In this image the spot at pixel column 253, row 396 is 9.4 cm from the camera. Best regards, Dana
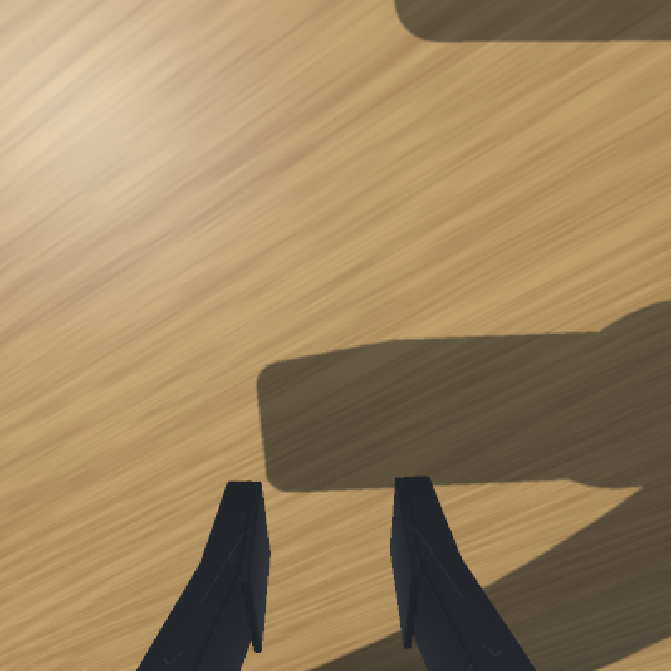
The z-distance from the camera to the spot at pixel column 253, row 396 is 9.4 cm.
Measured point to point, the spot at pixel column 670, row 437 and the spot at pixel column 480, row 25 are 8.6 cm apart.
